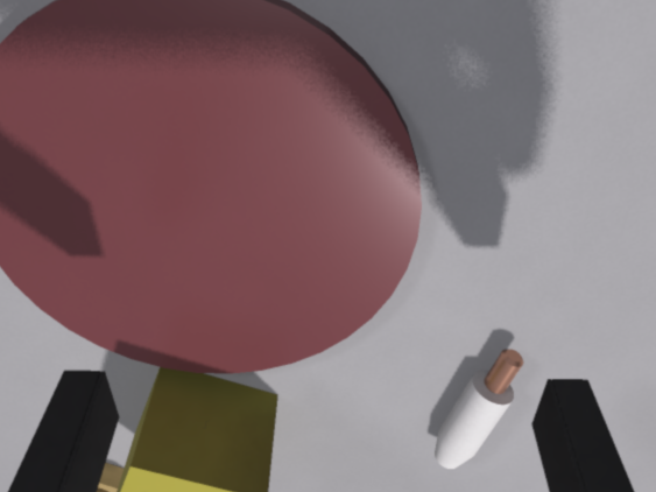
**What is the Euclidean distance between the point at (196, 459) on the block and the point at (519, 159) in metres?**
Estimated: 0.092 m.

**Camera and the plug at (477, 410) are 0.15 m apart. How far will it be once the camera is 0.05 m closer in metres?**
That comes to 0.1 m.

